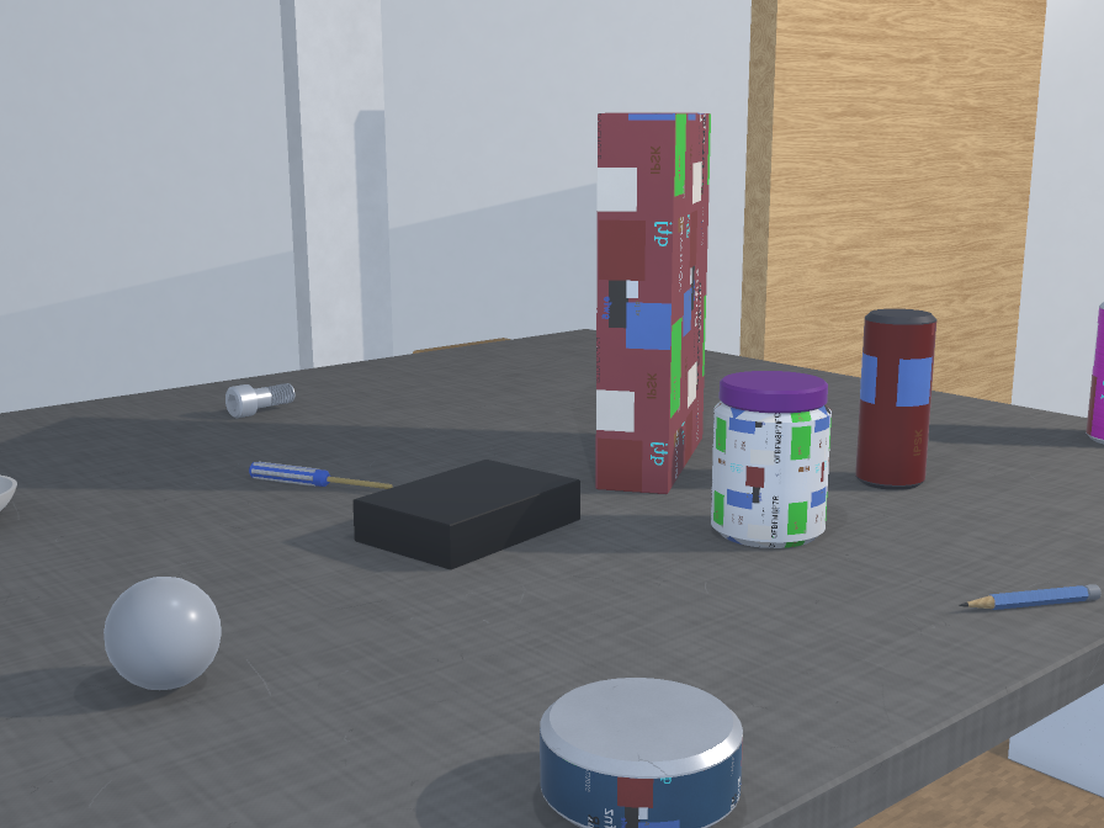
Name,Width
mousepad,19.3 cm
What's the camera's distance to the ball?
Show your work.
True size ≈ 5.5 cm
Opposite edges: (104, 633), (221, 633)
Size in pixels = 221 − 104 = 117 px
Focal length ≈ 1260 px
Depth = focal length × true size / size in pixels = 1260 × 5.5 / 117 = 59.2 cm
